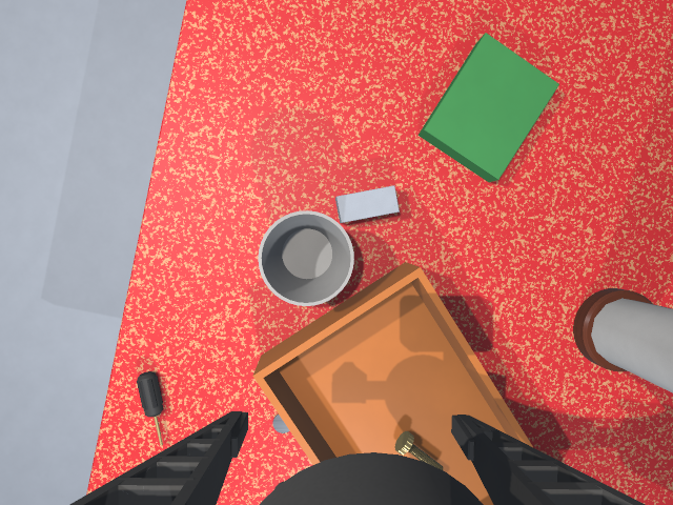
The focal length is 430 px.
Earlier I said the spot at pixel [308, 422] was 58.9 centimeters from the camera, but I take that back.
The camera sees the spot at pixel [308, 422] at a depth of 44.9 centimeters.
